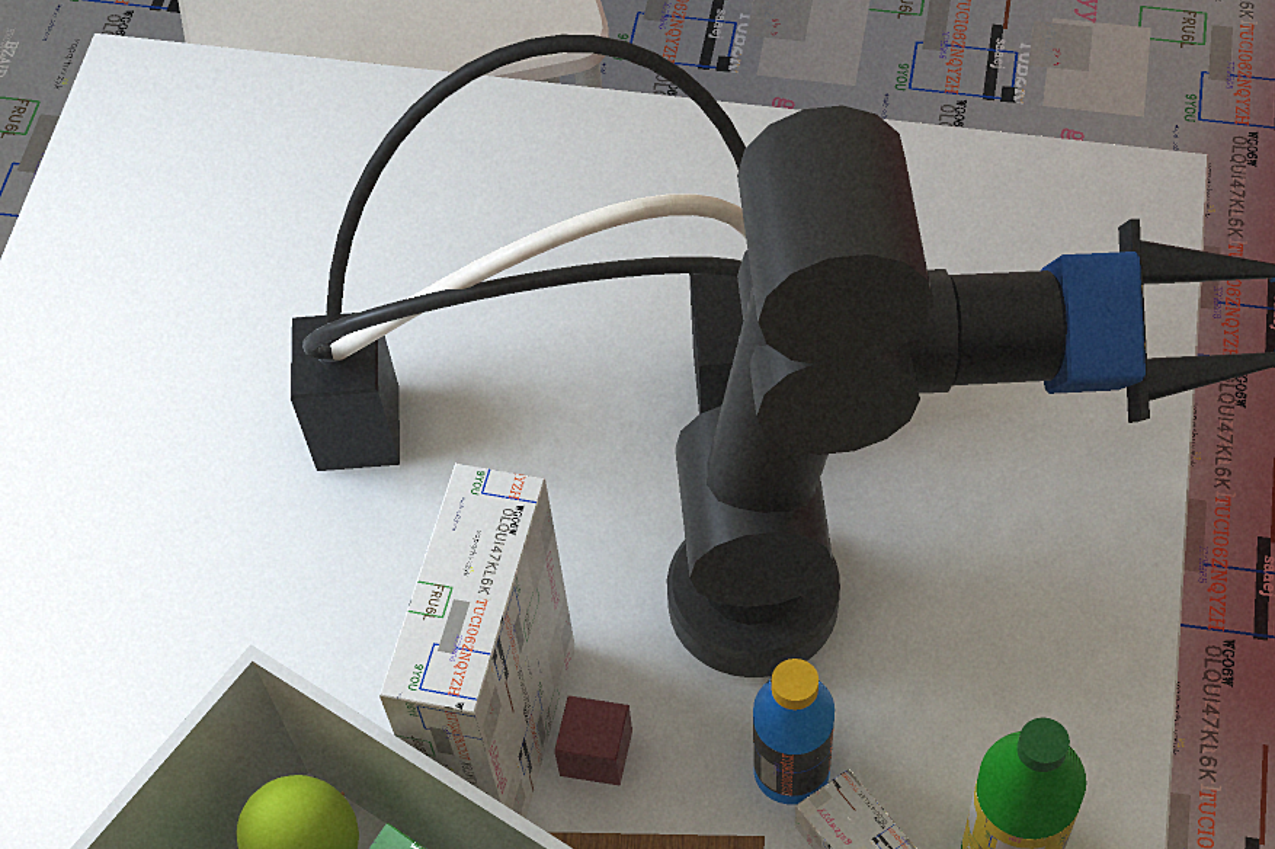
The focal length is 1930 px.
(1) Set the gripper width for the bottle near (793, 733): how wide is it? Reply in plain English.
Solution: It's about 51 millimetres across.
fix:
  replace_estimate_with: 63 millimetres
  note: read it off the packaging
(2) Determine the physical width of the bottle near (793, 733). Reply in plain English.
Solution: 63 millimetres, going by the figure you gave.
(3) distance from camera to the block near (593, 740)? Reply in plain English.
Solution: 1624 millimetres.
